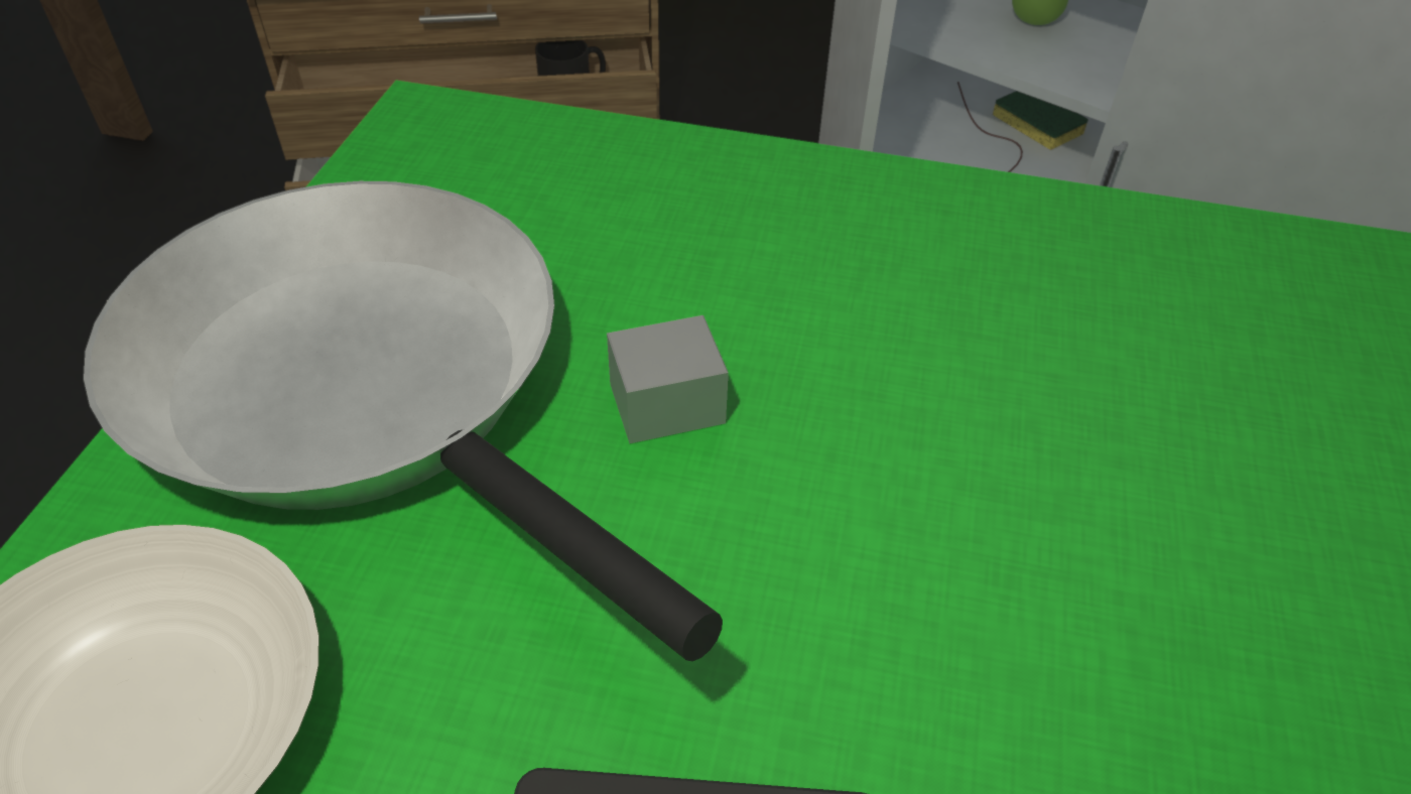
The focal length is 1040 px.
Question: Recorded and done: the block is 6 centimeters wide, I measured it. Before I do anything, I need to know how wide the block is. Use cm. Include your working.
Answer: Physical size ≈ 6.0 cm (your figure)
No estimate is needed, so the answer is 6.0 cm.
